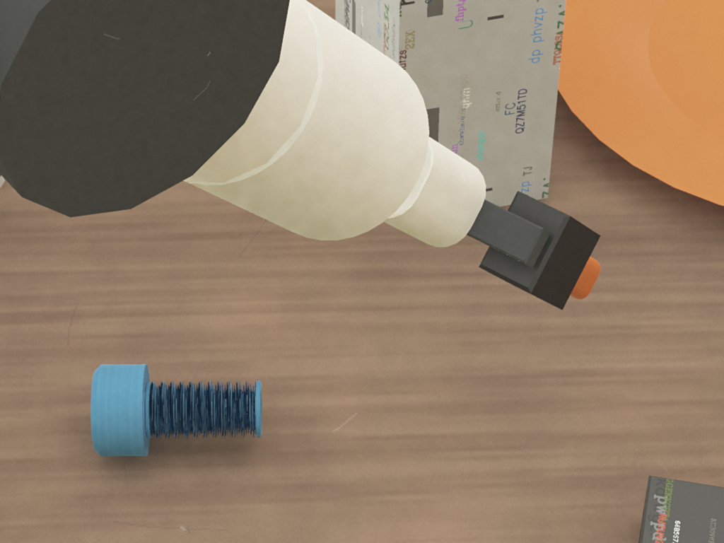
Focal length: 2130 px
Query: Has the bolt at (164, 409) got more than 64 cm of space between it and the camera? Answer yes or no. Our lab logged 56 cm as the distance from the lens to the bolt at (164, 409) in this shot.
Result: No.
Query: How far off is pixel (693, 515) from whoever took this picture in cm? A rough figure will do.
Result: Measured from the camera, pixel (693, 515) is 53 cm away.
